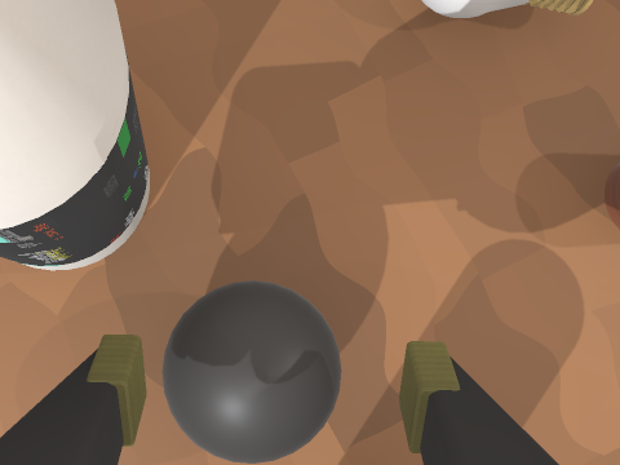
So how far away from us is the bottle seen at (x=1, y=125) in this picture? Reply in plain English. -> The range from the camera to the bottle seen at (x=1, y=125) is 7.7 centimeters.
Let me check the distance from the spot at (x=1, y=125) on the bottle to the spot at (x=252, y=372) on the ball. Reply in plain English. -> Straight-line distance, the spot at (x=1, y=125) on the bottle to the spot at (x=252, y=372) on the ball: 8 centimeters.
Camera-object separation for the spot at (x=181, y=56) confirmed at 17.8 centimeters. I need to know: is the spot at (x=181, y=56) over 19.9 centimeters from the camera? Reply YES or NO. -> NO
